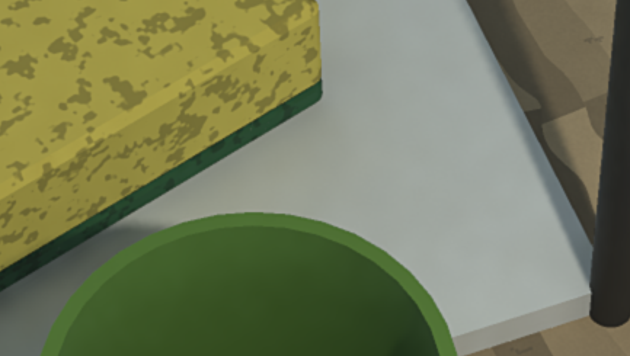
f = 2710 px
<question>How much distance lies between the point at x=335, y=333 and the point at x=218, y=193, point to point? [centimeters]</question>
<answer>approx. 8.5 cm</answer>
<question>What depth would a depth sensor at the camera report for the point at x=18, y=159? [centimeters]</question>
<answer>approx. 54.8 cm</answer>
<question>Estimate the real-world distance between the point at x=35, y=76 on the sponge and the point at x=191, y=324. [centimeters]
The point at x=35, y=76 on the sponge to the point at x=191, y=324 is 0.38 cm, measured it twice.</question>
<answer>About 8.2 cm, going by the photo. Is 0.38 cm a typo?</answer>
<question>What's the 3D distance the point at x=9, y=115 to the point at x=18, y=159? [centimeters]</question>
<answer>approx. 1.1 cm</answer>
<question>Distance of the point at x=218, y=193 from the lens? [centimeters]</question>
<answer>approx. 58.1 cm</answer>
